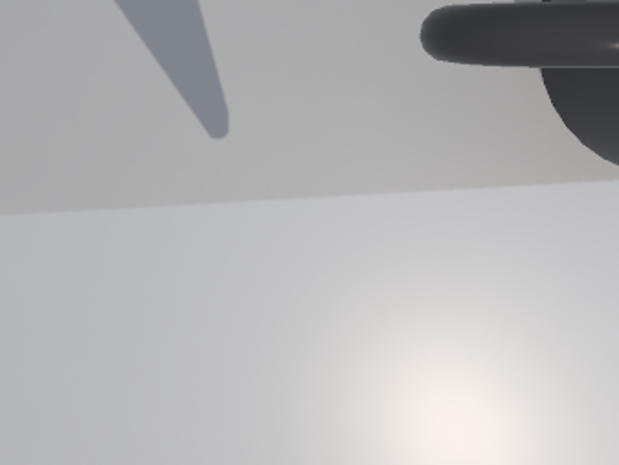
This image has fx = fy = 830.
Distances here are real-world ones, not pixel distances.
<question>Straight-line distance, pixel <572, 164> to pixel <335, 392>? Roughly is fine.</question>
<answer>8 cm</answer>
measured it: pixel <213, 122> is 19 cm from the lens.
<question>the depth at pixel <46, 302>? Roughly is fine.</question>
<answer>20 cm</answer>
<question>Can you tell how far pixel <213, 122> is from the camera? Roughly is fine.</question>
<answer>19 cm</answer>
